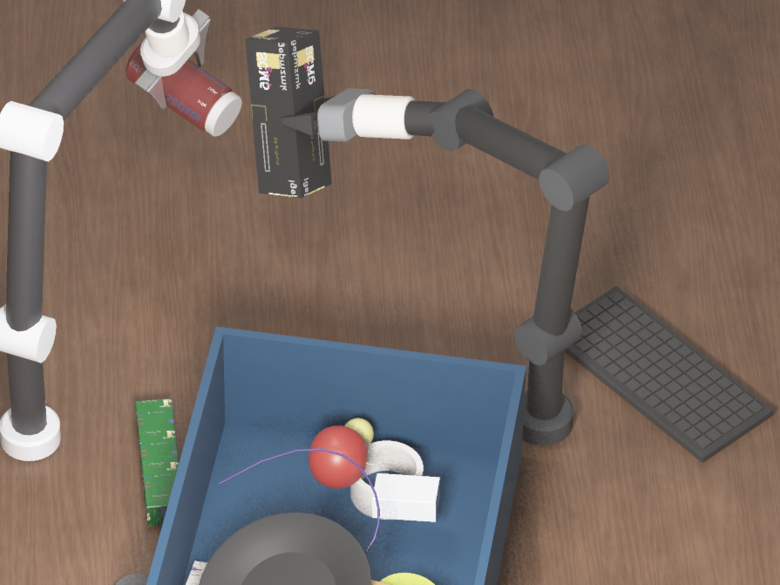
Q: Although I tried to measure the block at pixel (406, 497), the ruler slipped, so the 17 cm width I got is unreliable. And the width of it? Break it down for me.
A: Distance ≈ 518.6 cm
Opposite edges: (378, 495), (439, 499)
Size in the image = √((439 - 378)² + (499 - 495)²) = 61 px
Focal length ≈ 4130 px
Real size = distance × size in the image / focal length = 518.6 × 61 / 4130 = 7.7 cm
